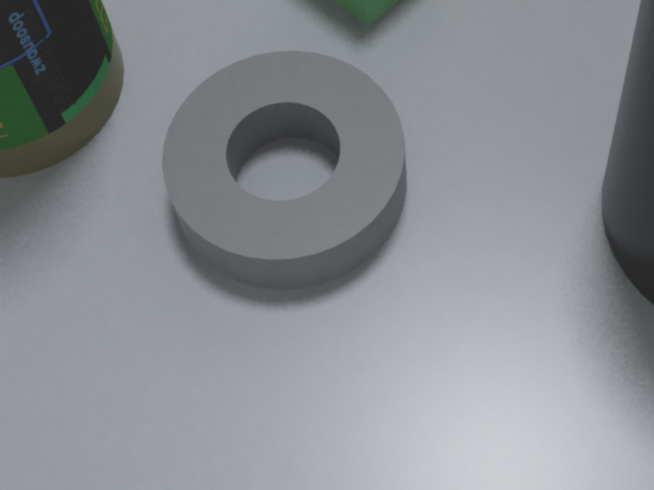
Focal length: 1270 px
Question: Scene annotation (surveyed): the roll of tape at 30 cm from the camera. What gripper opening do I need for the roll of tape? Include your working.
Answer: Depth = 30.0 cm (given)
Edges: (175, 211), (401, 127)
Apparent size = sqrt((401 - 175)^2 + (211 - 127)^2) = 241 px
Actual size = depth * apparent size / focal length = 30.0 * 241 / 1270 = 5.7 cm
